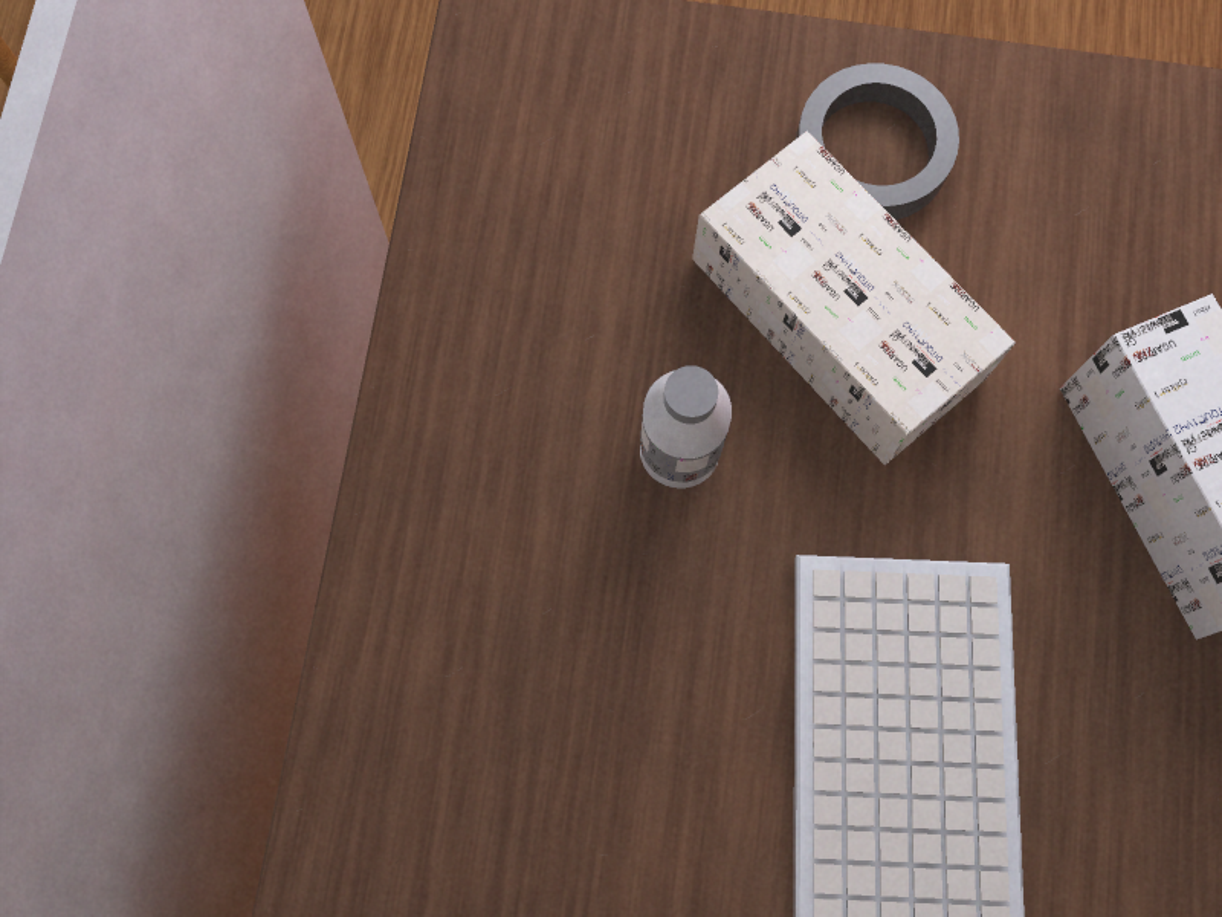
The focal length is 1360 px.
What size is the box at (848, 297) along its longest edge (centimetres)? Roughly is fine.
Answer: 19 centimeters
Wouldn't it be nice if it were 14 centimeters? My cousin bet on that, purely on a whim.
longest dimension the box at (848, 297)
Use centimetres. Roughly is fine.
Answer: 19 centimeters
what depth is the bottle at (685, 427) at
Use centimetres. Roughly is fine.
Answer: 76 centimeters
